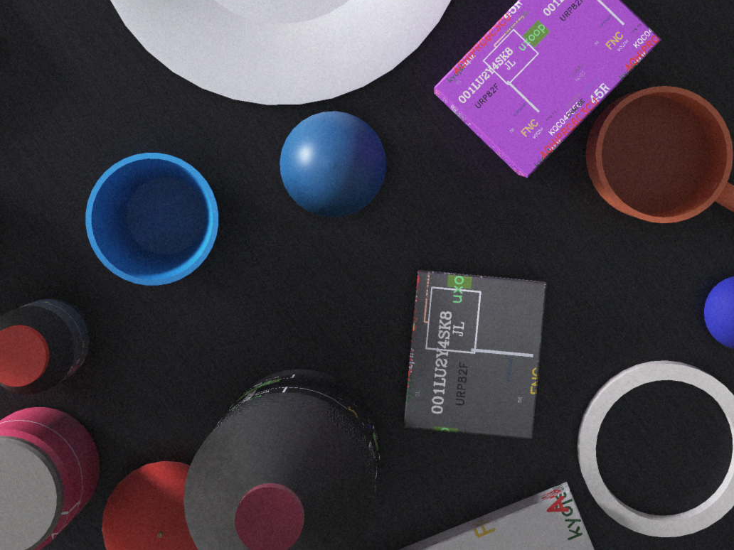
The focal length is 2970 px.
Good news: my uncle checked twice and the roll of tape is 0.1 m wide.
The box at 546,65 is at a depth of 1.5 m.
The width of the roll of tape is 0.1 m.
